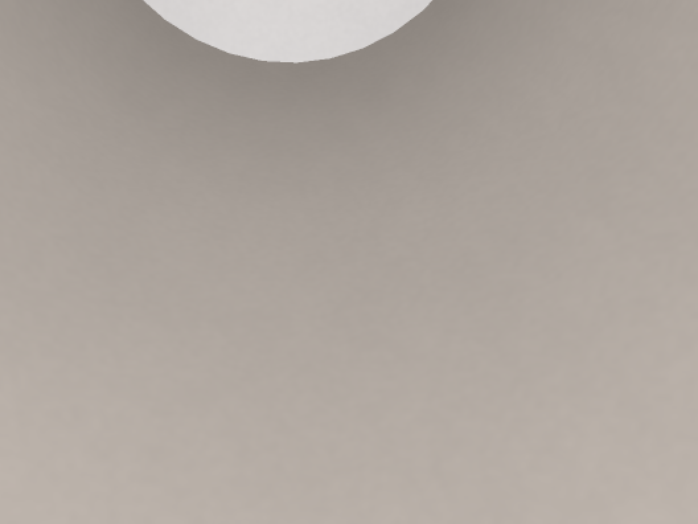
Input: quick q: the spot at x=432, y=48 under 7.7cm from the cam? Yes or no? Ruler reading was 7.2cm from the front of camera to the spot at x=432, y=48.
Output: Yes.
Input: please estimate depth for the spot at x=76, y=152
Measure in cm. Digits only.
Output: 5.2
